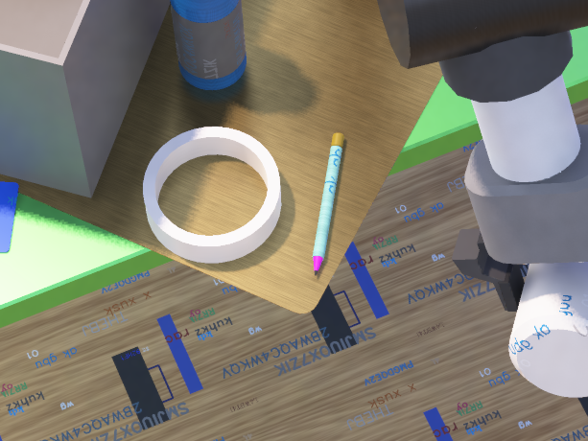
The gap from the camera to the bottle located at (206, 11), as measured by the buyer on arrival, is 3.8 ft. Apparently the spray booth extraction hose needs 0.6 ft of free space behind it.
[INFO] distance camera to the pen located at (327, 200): 3.9 ft.
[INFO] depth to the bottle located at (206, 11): 3.8 ft.
